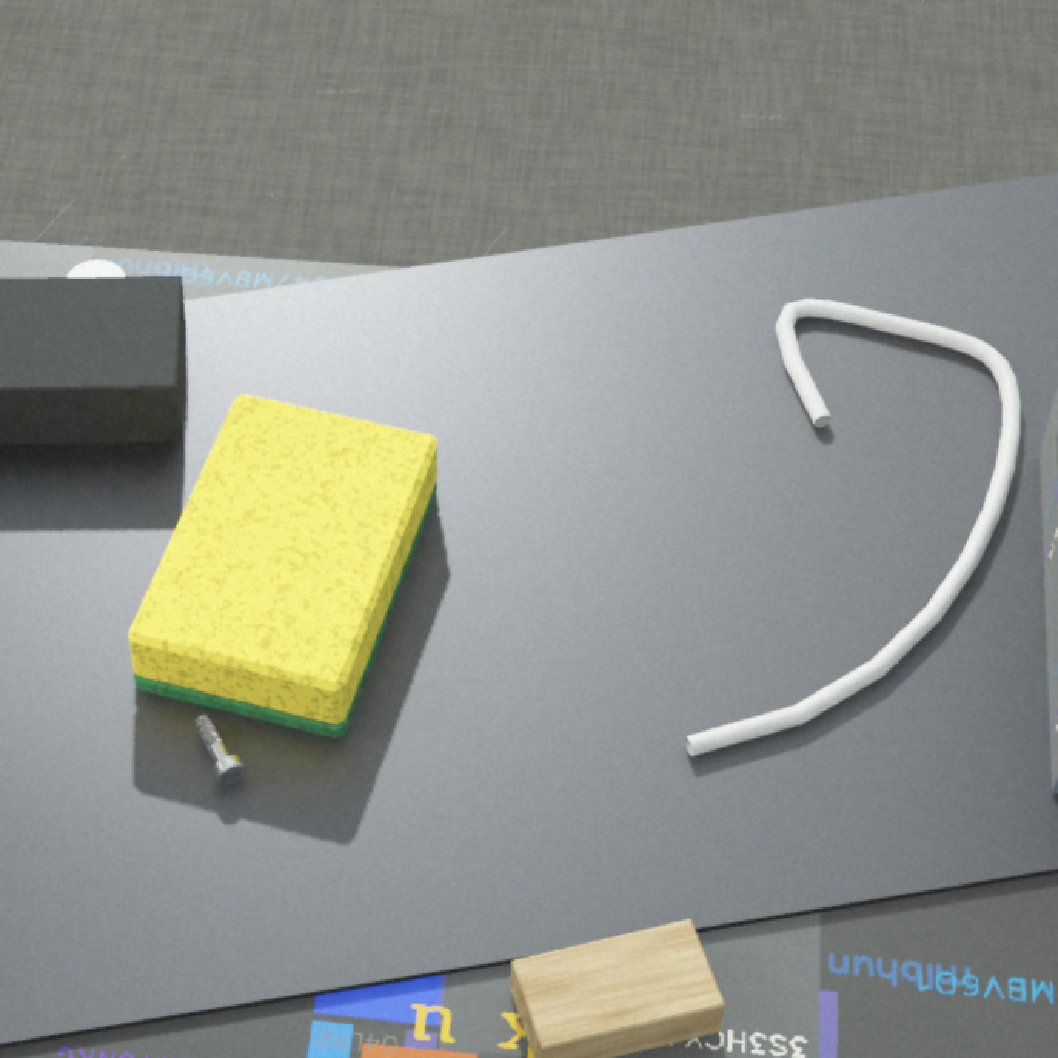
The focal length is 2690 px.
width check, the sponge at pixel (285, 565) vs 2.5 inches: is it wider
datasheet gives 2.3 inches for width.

No.

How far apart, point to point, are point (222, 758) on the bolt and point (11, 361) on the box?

5.2 inches.

